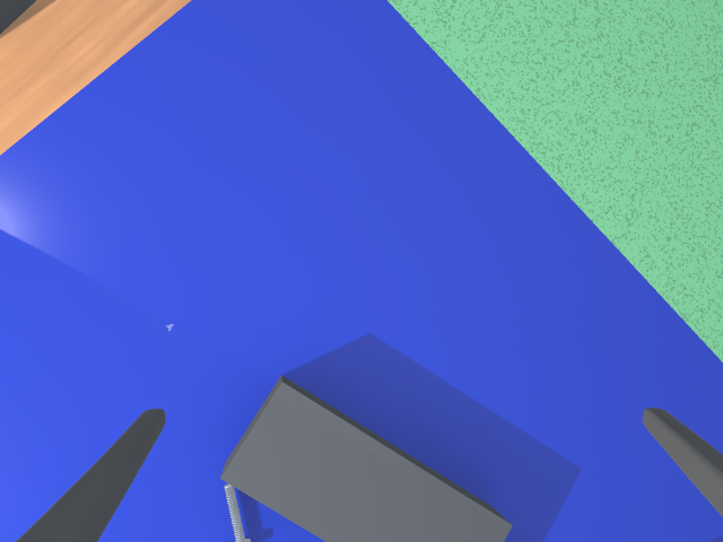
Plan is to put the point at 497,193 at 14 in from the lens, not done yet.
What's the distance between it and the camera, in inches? Roughly 10.2 in.
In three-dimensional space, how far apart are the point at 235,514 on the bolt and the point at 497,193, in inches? ~7 in
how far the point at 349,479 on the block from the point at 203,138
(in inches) Just about 6 in.
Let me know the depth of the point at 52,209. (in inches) Estimated at 9 in.
